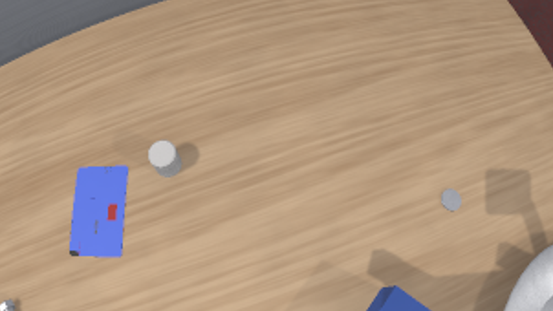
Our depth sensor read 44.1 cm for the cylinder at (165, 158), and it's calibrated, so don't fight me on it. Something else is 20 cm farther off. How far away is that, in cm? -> 64.1 cm
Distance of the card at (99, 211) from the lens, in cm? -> about 45.4 cm
